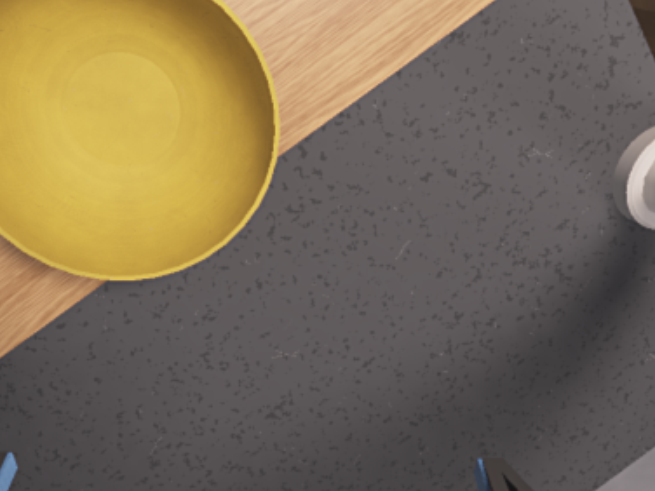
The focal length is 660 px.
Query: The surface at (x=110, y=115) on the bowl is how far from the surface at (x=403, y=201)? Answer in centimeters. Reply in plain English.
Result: Estimated: 23.6 centimeters.
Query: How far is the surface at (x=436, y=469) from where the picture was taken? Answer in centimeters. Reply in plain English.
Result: The depth is 65.8 centimeters.
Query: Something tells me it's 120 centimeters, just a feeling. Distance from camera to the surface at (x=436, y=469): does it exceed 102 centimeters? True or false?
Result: false
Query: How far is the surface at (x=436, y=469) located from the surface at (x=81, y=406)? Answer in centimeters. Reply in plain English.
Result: Estimated: 34.9 centimeters.
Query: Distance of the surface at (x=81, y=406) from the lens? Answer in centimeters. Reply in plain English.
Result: 53.3 centimeters.
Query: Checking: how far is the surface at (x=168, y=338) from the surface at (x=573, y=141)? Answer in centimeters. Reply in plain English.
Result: Close to 37.5 centimeters.
